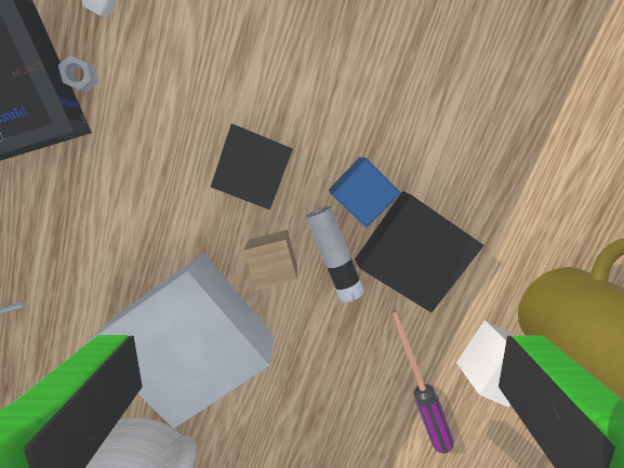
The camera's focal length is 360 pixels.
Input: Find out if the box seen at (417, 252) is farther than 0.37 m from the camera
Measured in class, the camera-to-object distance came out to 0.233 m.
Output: no
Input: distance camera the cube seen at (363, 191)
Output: 0.214 m from the camera.
